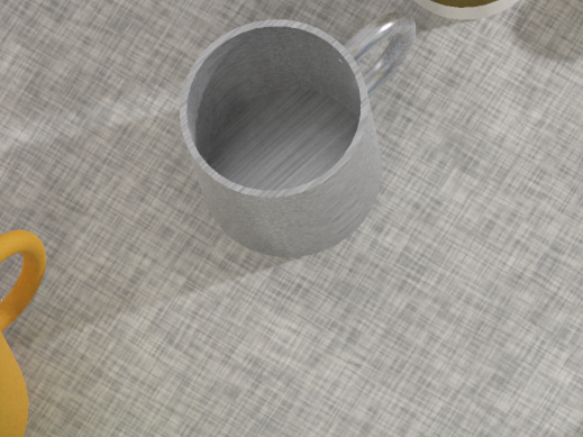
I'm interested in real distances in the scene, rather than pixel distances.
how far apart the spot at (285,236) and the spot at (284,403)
0.07 metres
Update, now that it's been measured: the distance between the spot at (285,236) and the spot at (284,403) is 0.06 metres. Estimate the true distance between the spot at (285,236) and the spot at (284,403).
0.06 metres
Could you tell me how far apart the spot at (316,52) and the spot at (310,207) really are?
0.06 metres
